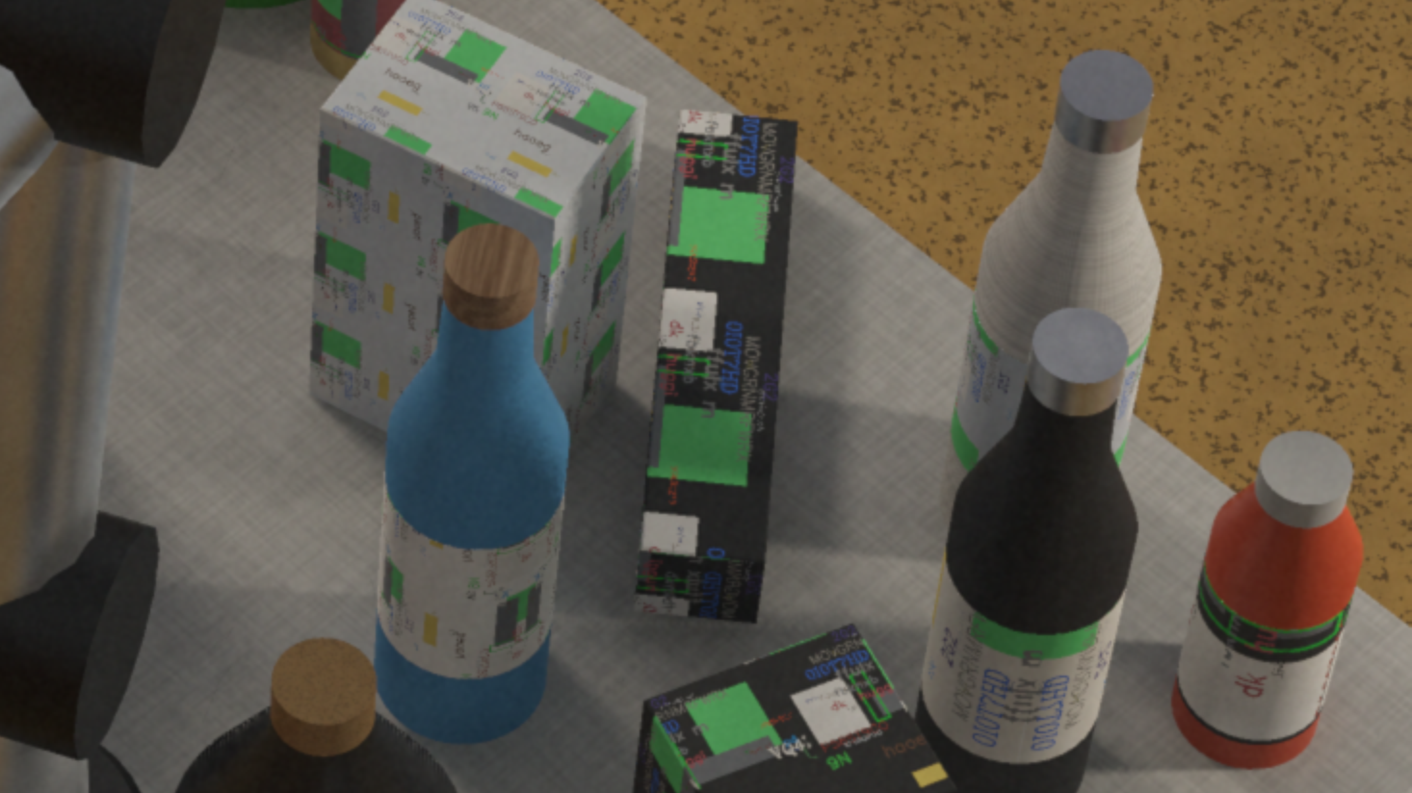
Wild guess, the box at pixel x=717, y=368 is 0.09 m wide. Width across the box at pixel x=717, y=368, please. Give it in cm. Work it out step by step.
Distance: about 211.9 cm
Opposite edges: (658, 360), (779, 371)
Span in pixels = sqrt((779 - 658)^2 + (371 - 360)^2) = 121 px
Focal length: about 6000 px
True span = distance * span in pixels / focal length = 211.9 * 121 / 6000 = 4.3 cm
